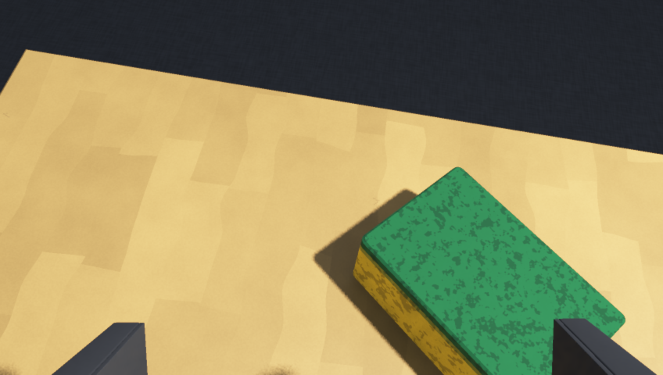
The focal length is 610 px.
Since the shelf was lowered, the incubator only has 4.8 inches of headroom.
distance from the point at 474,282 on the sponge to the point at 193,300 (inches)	4.6
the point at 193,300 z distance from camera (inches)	10.2
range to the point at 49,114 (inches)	12
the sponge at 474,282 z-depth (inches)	9.2
